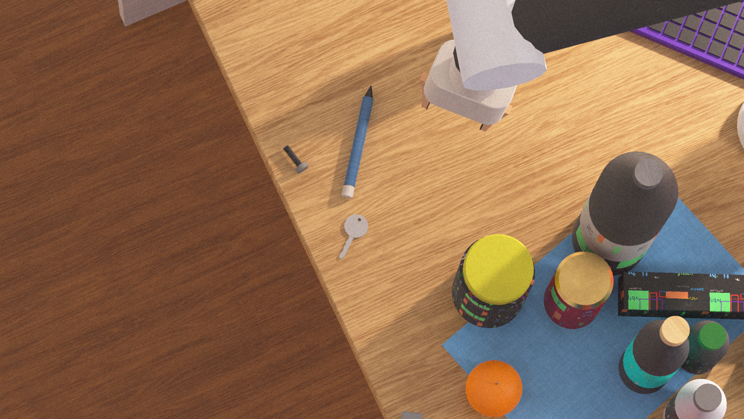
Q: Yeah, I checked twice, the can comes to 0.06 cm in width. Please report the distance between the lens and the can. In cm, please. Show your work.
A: 0.06 cm can't be right, so I'll go by the picture.
Physical size ≈ 6.4 cm
Edges: (553, 276), (603, 304)
Size in the image = √((603 − 553)² + (304 − 276)²) = 57 px
Focal length ≈ 2710 px
Distance from the camera = focal length × physical size / size in the image = 2710 × 6.4 / 57 = 304.3 cm
